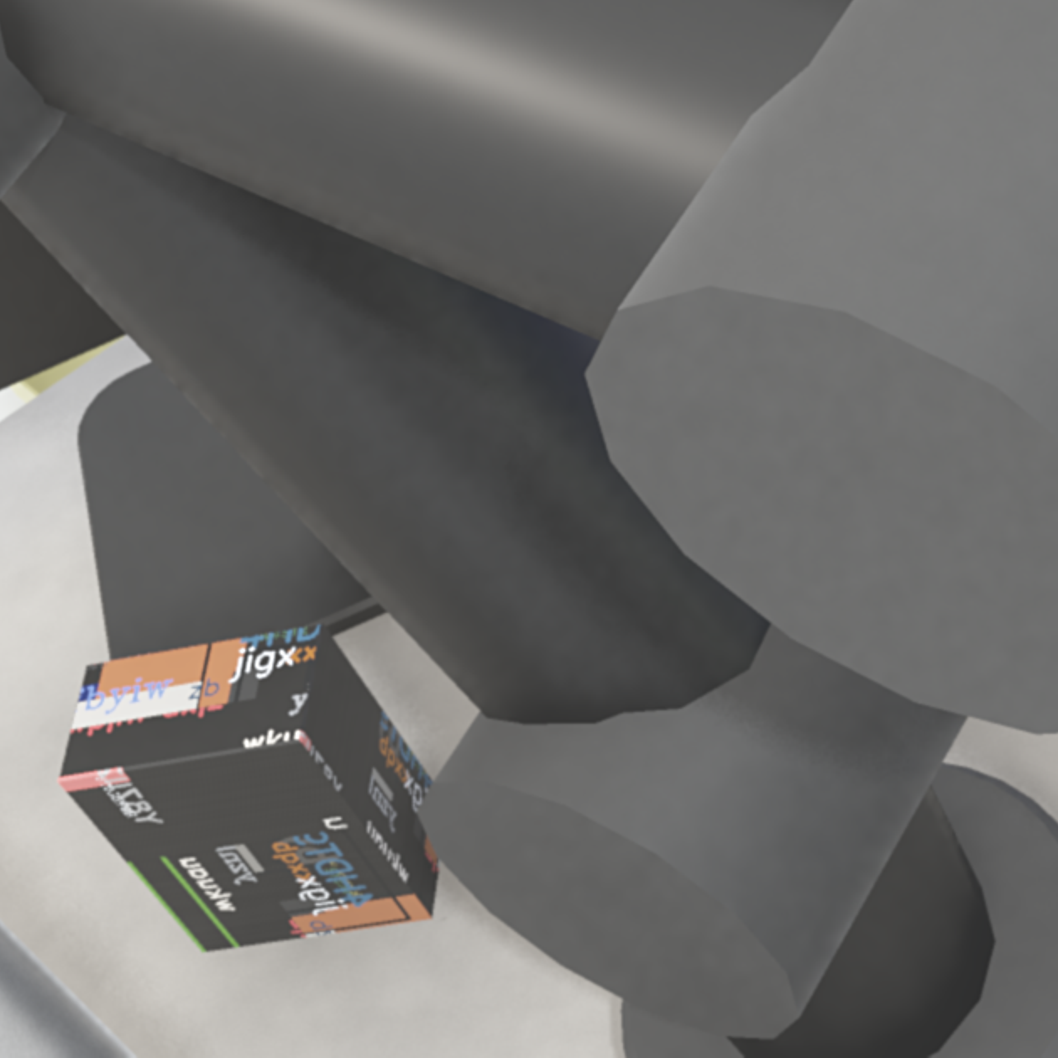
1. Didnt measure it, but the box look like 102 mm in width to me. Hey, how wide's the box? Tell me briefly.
Around 104 mm across.
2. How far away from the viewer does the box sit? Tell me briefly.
Somewhere near 914 mm.
